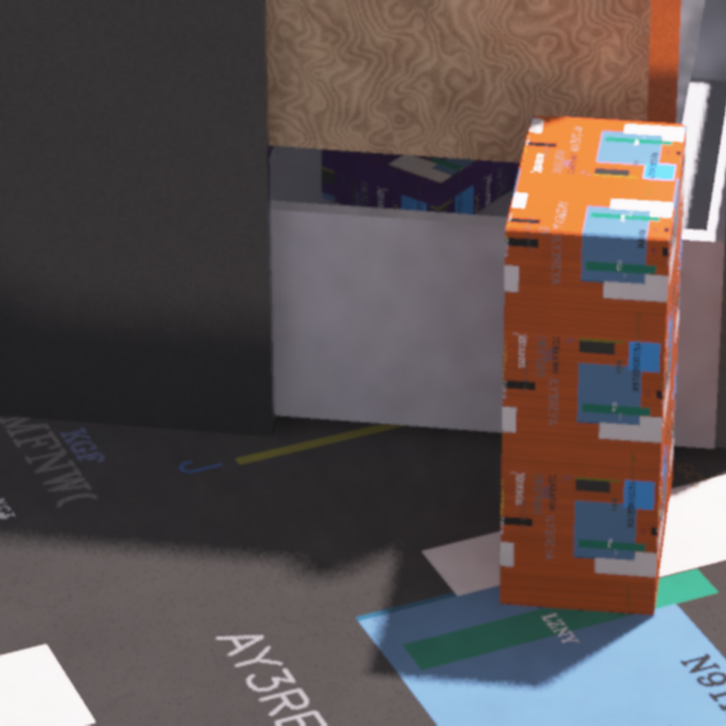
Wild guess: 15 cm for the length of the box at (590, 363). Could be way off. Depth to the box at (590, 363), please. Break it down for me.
Actual size ~ 19.6 cm
Opposite edges: (577, 608), (598, 120)
Size in pixels = sqrt((598 - 577)**2 + (608 - 120)**2) = 488 px
Focal length ~ 3750 px
Depth = focal length * actual size / size in pixels = 3750 * 19.6 / 488 = 150.6 cm
